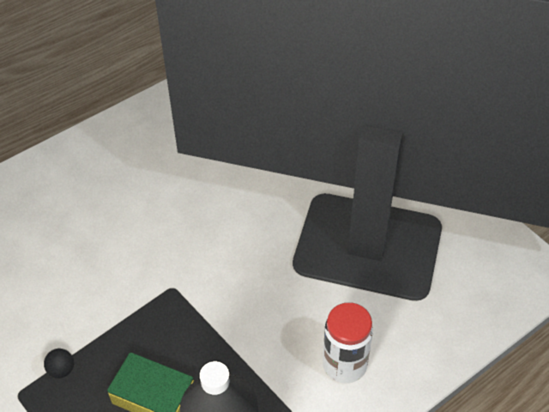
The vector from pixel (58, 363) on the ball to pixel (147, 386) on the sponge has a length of 13.5 centimetres.
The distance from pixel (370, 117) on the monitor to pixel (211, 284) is 38.3 centimetres.
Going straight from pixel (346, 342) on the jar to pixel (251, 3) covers 45.9 centimetres.
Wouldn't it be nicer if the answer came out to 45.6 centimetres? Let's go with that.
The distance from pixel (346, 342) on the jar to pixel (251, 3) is 45.9 centimetres.
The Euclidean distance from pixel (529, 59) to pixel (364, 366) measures 48.1 centimetres.
